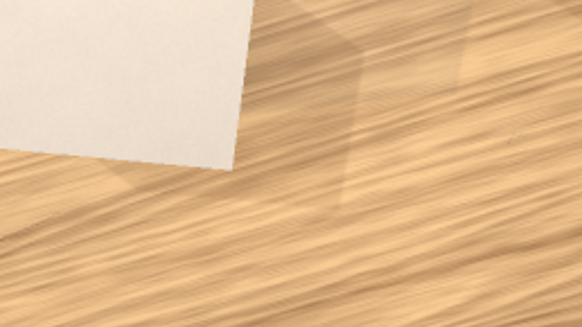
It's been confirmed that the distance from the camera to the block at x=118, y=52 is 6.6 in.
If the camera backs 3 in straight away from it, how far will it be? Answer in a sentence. That would be 9.6 in.
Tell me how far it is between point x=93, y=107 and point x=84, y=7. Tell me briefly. Straight line: 0.6 in.
